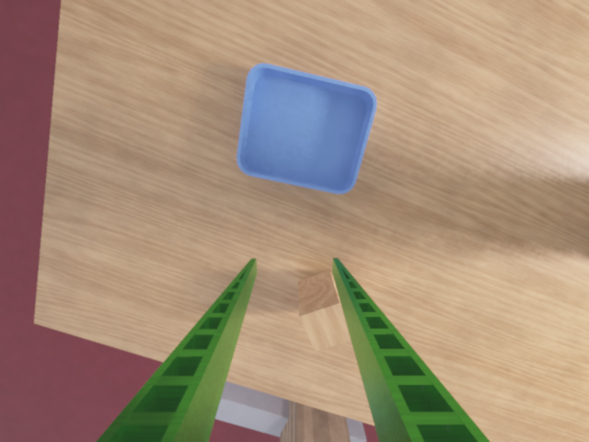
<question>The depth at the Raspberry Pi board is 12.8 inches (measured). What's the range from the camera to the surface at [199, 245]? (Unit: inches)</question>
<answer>9.5</answer>
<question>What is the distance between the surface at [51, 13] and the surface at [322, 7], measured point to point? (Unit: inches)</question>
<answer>50.8</answer>
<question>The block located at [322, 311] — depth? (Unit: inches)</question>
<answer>7.7</answer>
